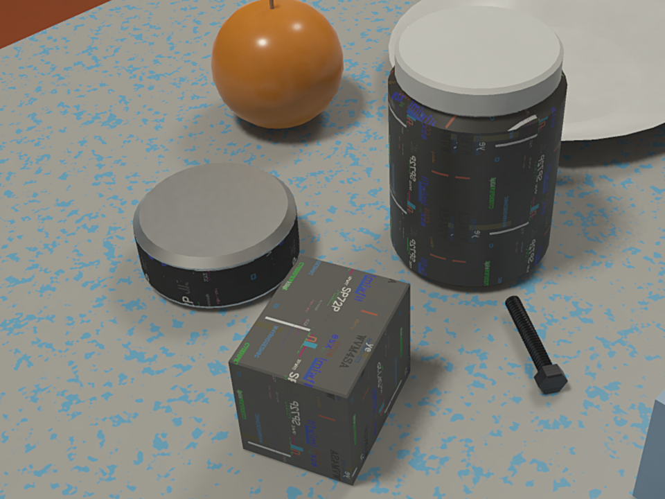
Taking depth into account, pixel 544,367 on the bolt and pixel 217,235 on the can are 0.17 m apart.
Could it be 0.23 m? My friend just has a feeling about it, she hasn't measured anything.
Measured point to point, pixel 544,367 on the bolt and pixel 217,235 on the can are 0.17 m apart.
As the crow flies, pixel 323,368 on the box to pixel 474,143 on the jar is 0.13 m.
